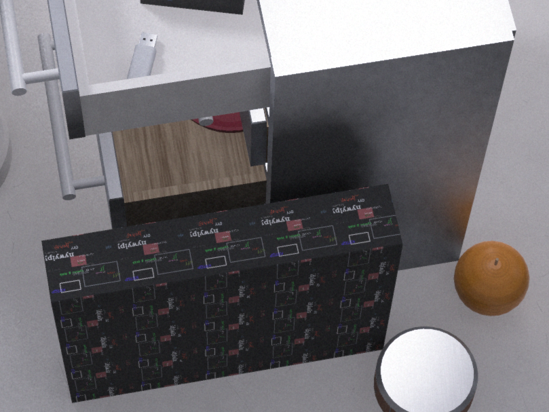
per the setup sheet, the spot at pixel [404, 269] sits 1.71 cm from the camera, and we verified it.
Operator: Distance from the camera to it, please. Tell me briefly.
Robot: About 1.71m, going by the photo. Is 1.71 cm a typo?
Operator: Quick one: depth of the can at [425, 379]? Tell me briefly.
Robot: 1.63m or so.
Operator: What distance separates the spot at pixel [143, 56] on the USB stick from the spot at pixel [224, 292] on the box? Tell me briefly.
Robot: I'd say 0.19m.
